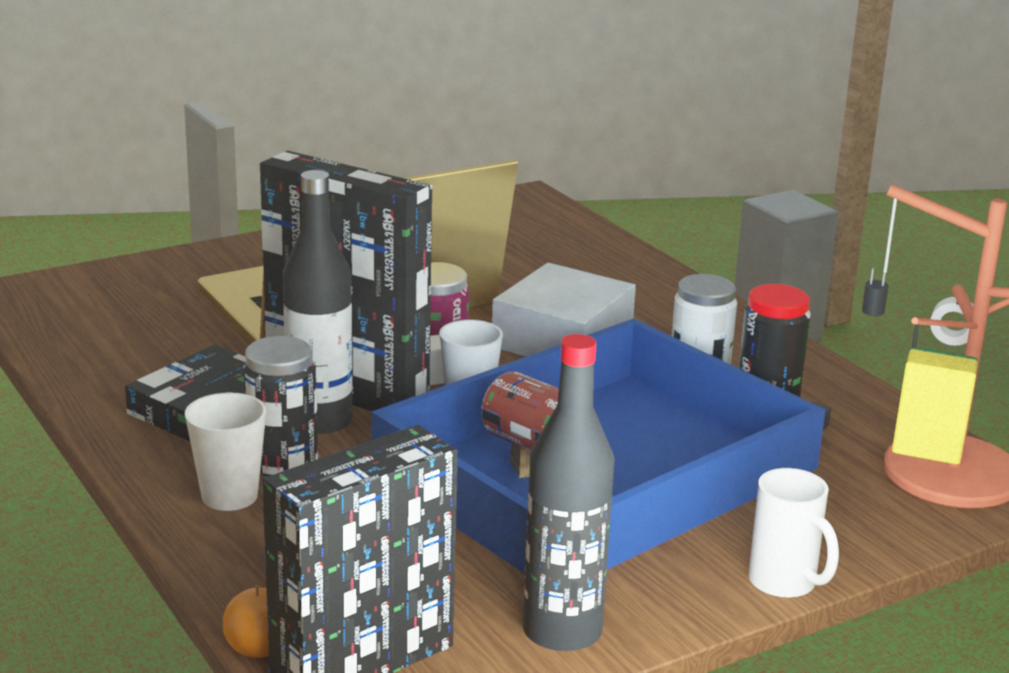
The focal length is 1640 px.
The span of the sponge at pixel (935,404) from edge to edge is 0.06 m.
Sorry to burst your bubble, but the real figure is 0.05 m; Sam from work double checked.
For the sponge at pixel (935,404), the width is 0.05 m.
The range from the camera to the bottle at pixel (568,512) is 1.14 m.
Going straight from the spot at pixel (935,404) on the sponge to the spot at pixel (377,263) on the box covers 0.5 m.
